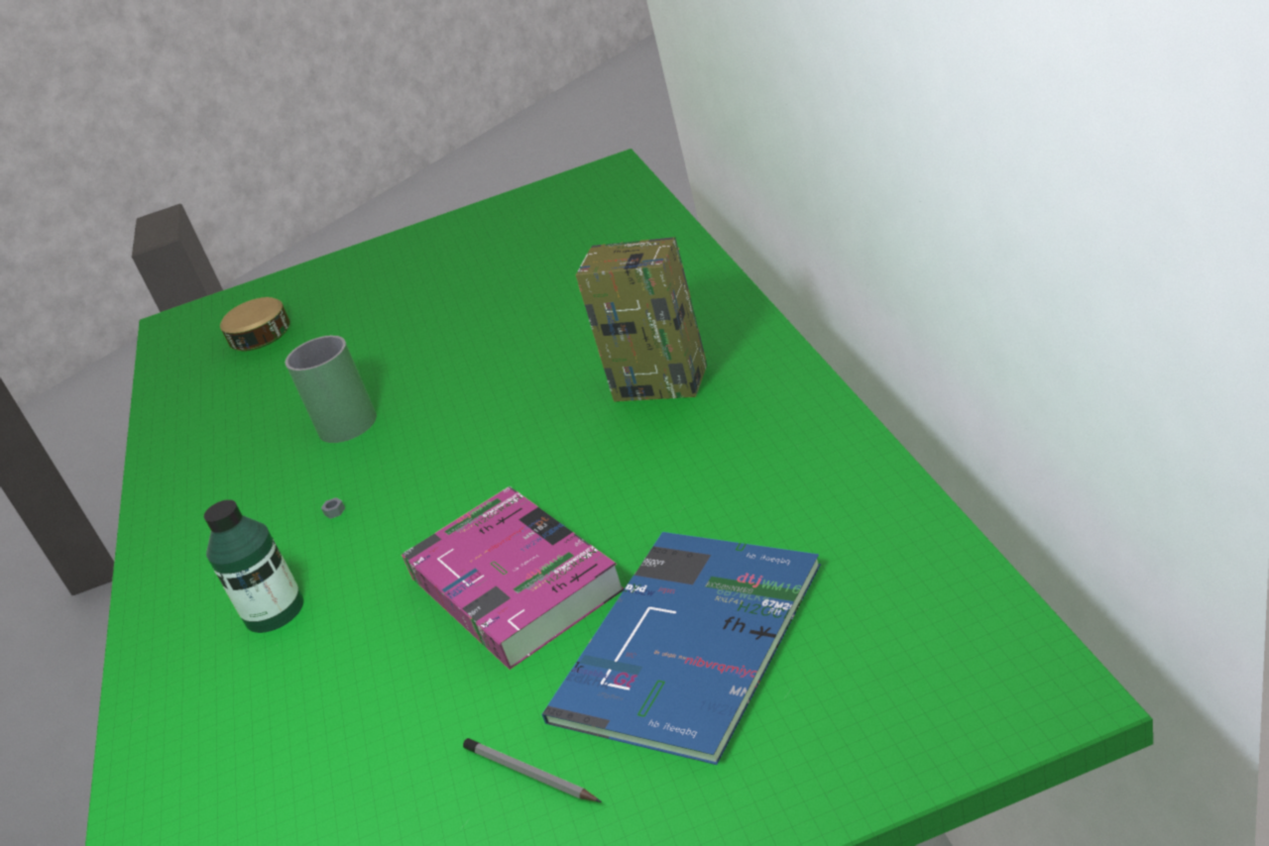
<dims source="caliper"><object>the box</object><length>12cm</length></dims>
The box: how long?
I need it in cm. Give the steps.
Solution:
Actual span ≈ 12.0 cm (from the question)
So the length is 12.0 cm.
